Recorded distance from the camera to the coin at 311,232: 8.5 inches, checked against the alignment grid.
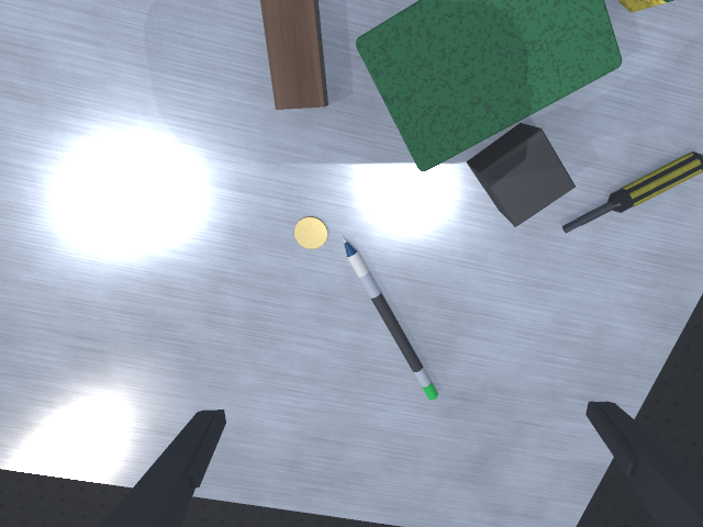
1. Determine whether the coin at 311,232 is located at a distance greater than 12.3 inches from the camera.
No
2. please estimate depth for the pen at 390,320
8.9 inches.
